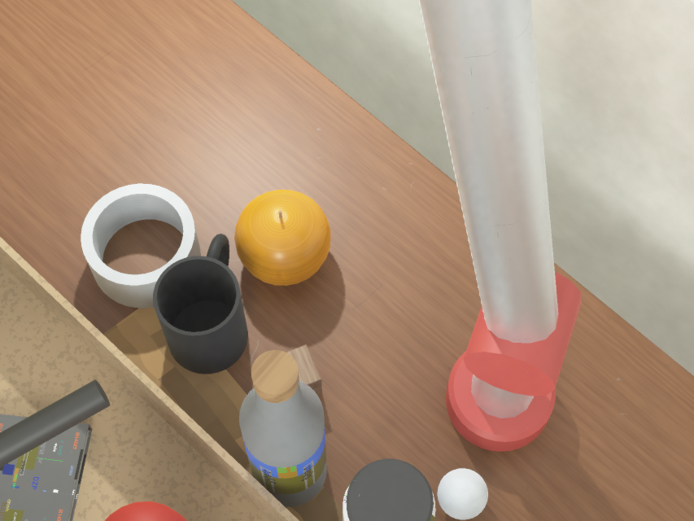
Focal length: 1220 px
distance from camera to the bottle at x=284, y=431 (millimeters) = 825
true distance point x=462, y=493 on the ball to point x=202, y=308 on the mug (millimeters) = 274
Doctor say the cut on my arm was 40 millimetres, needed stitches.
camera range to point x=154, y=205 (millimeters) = 1055
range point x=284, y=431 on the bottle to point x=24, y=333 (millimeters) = 316
